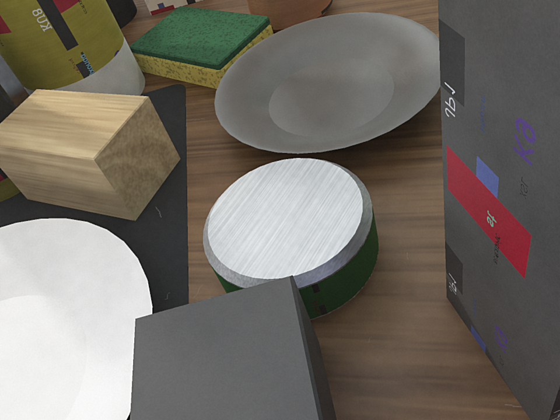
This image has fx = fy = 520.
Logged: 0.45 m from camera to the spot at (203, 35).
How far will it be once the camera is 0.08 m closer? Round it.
That would be 0.37 m.
